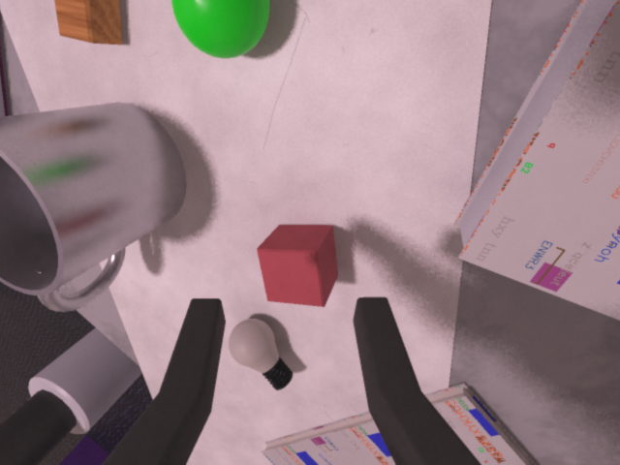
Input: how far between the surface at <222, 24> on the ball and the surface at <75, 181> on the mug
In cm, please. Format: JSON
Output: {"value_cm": 8.9}
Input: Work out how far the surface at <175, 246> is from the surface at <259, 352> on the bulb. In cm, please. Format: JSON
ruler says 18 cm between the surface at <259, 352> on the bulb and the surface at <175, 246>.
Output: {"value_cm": 18}
